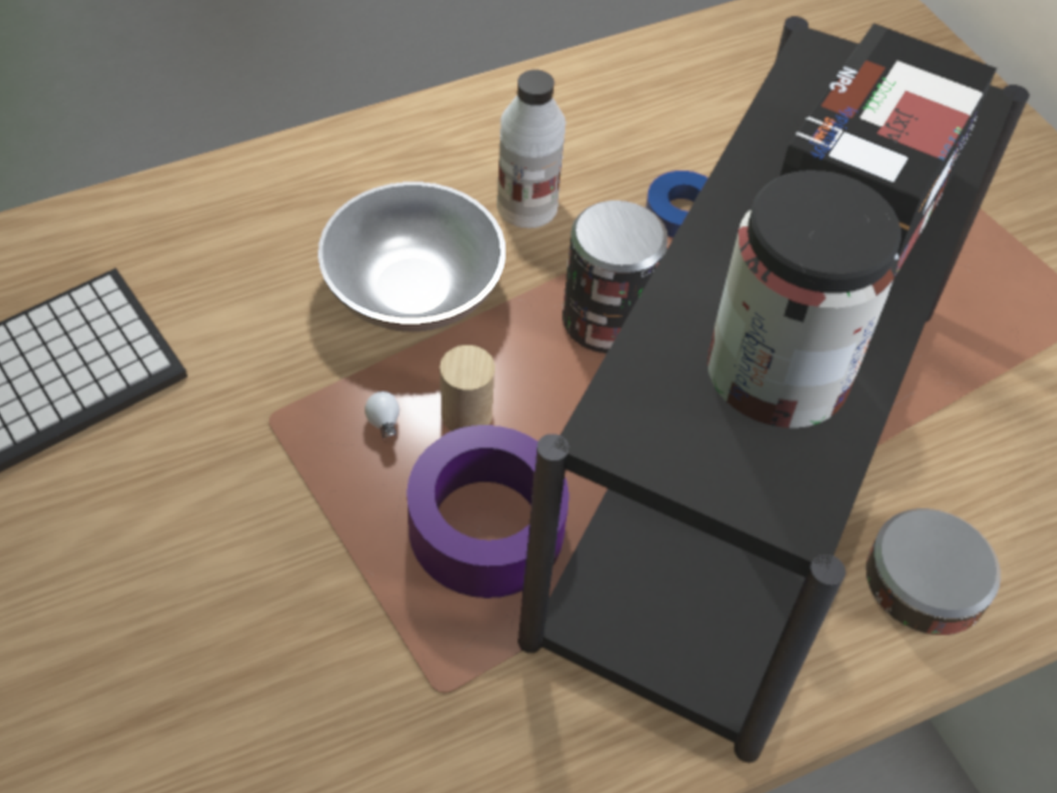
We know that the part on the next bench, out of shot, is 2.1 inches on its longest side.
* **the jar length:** 5.7 inches
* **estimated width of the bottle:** 2 inches
